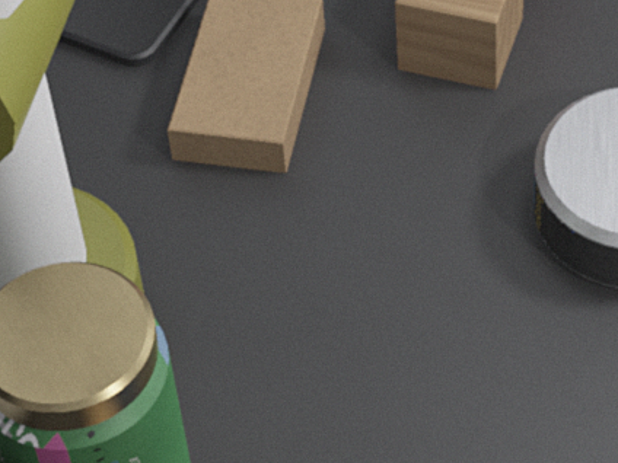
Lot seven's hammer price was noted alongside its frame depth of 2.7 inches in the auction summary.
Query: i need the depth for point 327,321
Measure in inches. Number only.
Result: 35.4
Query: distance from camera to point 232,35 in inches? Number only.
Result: 38
